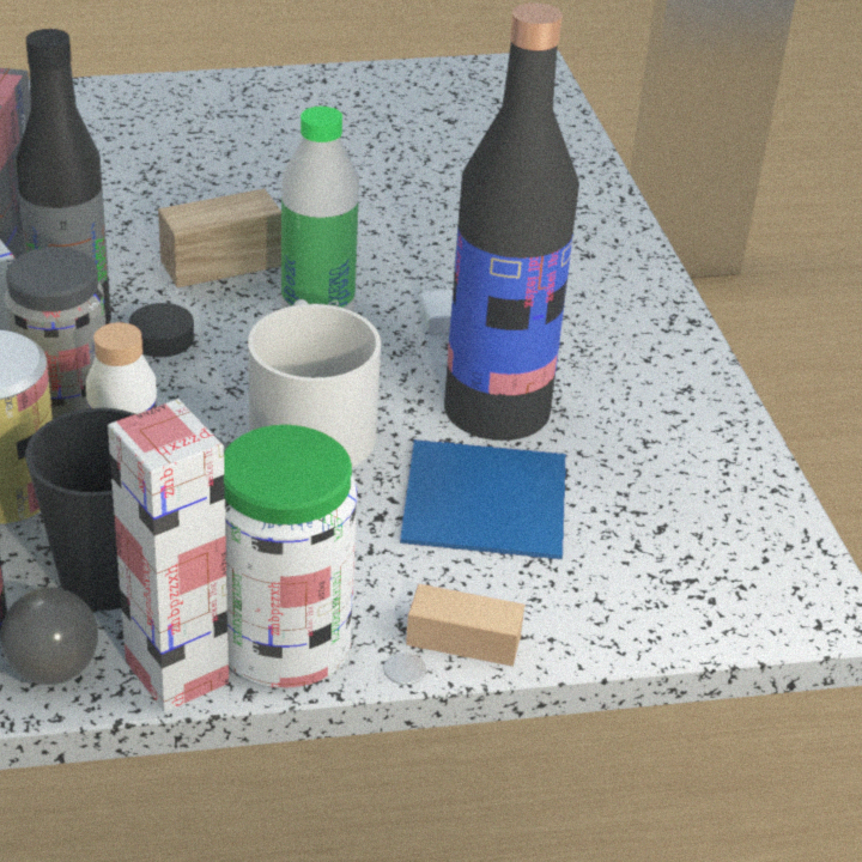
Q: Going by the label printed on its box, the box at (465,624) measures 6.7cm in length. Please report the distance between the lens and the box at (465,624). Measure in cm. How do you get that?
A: Physical span ~ 6.7 cm (your figure)
Opposite edges: (408, 613), (520, 635)
Apparent span = sqrt((520 - 408)**2 + (635 - 613)**2) = 114 px
Focal length ~ 1720 px
Depth = focal length * physical span / apparent span = 1720 * 6.7 / 114 = 101.1 cm
